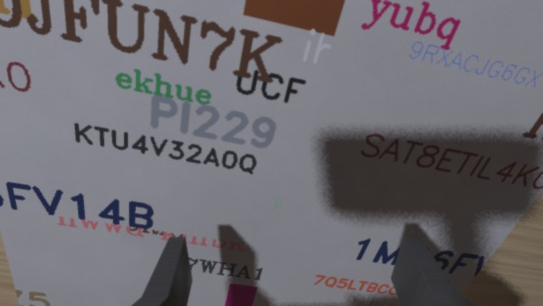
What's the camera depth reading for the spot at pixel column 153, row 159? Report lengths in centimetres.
11.8 cm
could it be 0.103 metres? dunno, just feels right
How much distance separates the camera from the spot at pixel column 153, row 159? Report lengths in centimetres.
11.8 cm
